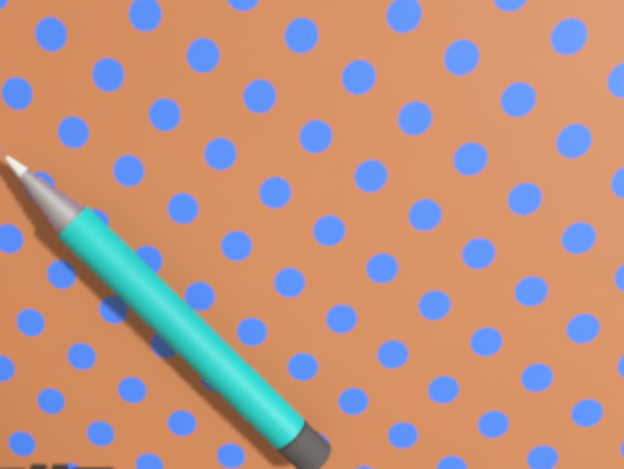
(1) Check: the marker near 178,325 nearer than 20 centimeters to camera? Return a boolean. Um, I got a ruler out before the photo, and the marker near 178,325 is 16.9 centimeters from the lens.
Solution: True
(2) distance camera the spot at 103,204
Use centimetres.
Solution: 17.2 centimeters
